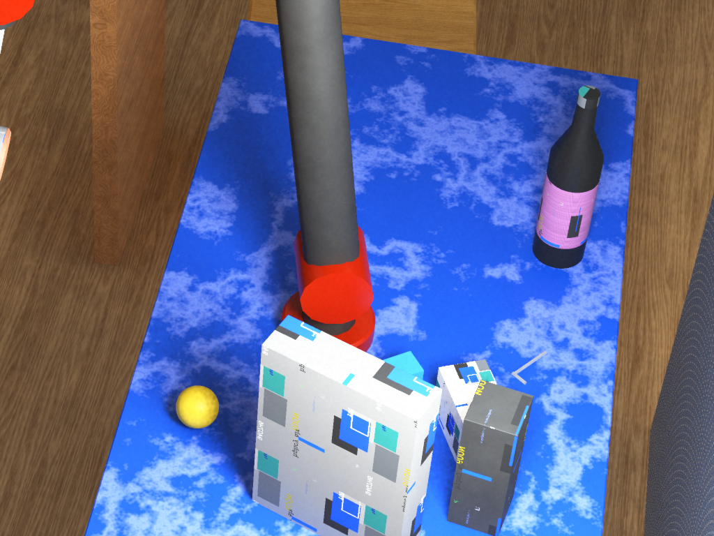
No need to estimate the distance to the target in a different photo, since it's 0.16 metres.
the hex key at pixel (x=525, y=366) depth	2.87 metres
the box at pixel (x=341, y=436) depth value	2.5 metres
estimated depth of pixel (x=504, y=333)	2.92 metres
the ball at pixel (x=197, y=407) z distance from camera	2.72 metres
